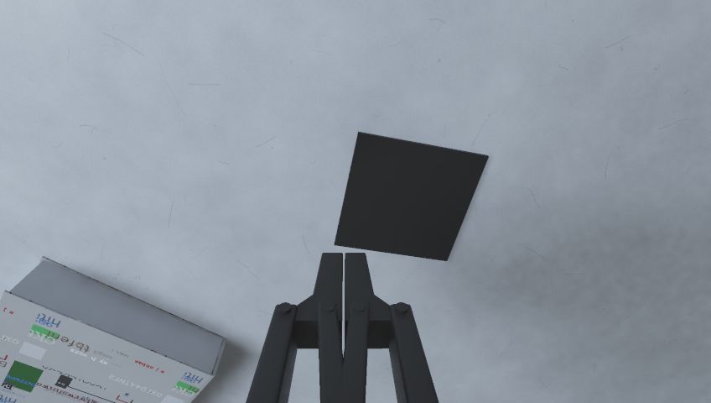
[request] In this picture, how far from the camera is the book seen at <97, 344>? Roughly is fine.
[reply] I'd say 10 inches.
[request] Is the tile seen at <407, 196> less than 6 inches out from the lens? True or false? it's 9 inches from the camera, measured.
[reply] False
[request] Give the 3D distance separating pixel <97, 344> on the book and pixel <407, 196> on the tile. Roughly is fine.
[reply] I get 8 inches.
